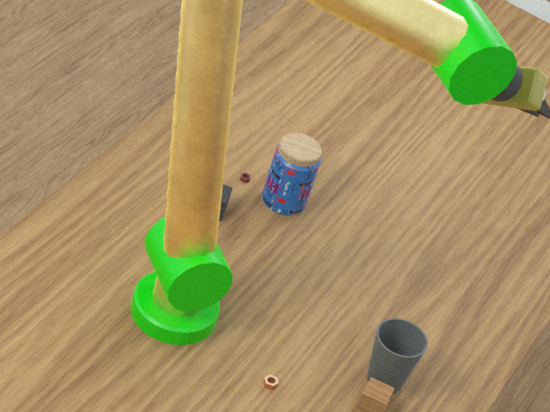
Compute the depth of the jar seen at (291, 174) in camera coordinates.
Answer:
It's roughly 262 cm from the lens.
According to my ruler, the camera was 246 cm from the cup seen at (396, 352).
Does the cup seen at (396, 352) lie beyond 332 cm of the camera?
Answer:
no
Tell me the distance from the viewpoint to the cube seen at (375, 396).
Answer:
238 cm.
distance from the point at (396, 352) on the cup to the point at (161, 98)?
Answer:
177 cm
